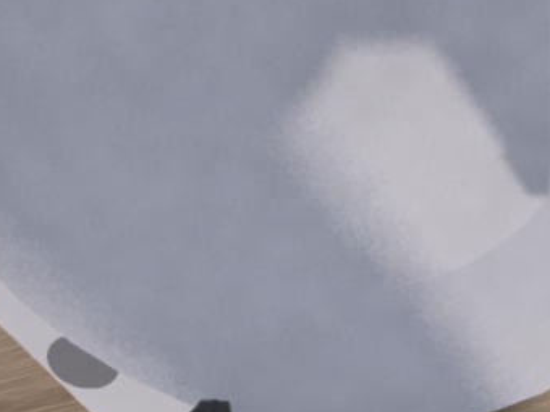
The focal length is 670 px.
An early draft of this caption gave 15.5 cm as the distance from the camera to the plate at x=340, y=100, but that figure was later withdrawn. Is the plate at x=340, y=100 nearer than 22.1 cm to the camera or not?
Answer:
yes
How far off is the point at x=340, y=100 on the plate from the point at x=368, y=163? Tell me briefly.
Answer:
1.8 cm
